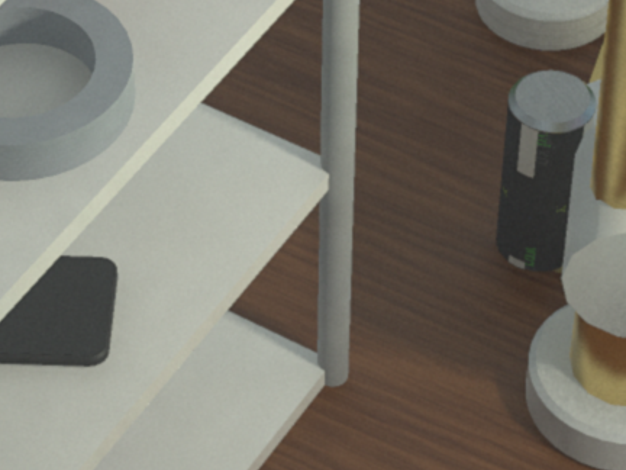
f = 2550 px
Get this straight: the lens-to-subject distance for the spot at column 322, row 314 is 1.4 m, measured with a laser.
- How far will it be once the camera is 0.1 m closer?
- 1.3 m
